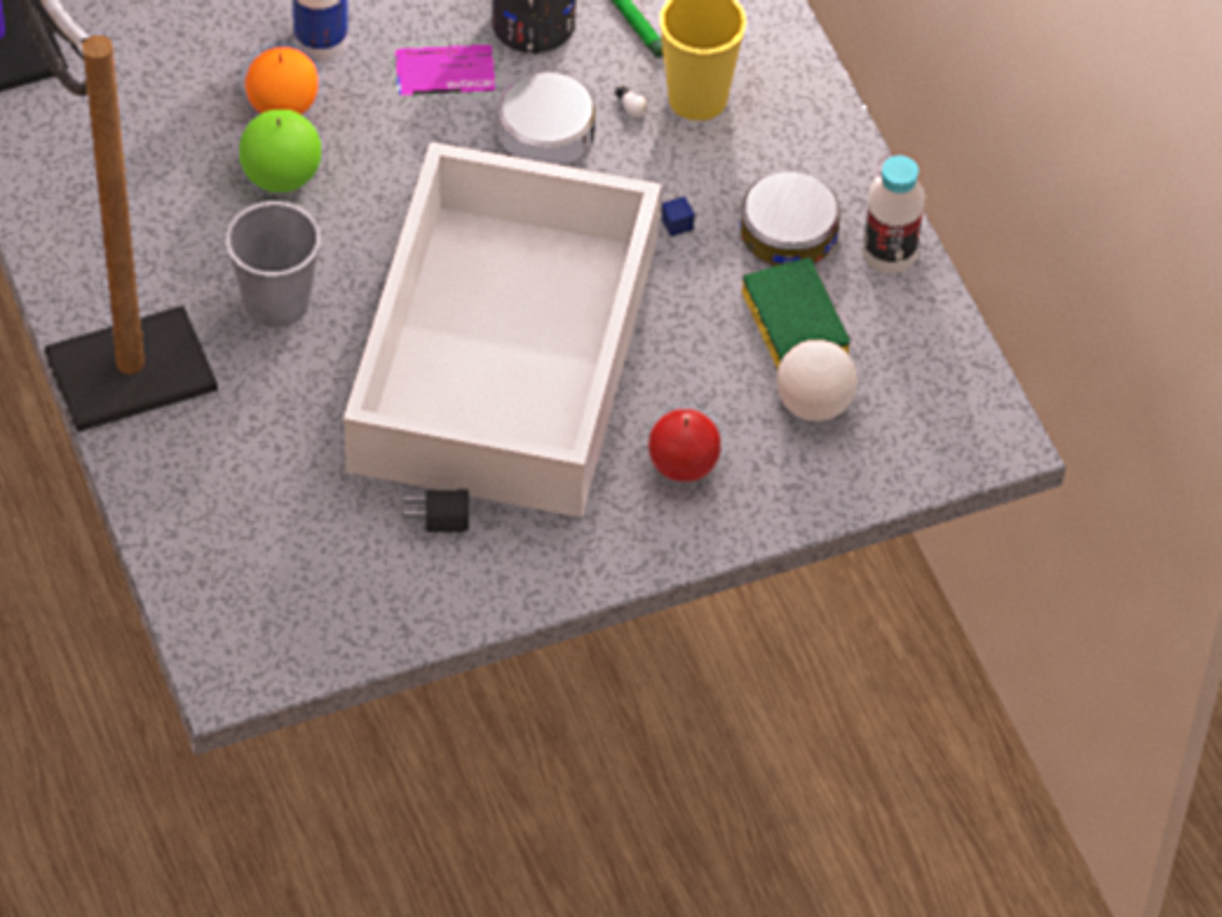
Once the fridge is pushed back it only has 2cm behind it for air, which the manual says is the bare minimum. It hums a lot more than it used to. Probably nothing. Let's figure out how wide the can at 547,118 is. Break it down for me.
Distance ≈ 377.4 cm
Endpoints: (498, 119), (594, 119)
Size in pixels = 594 − 498 = 96 px
Focal length ≈ 4350 px
Real size = distance × size in pixels ÷ focal length = 377.4 × 96 ÷ 4350 = 8.3 cm
